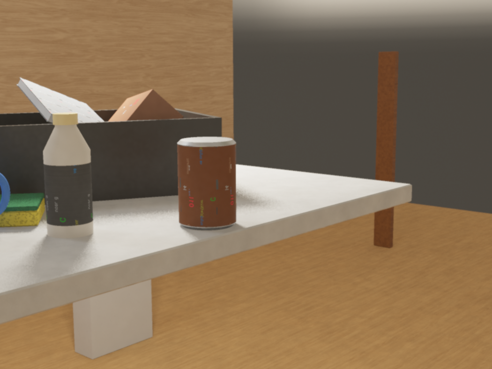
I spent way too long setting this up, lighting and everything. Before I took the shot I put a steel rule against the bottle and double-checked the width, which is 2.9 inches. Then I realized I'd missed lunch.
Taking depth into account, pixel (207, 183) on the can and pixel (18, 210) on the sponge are 13 inches apart.
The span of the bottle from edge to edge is 2.9 inches.
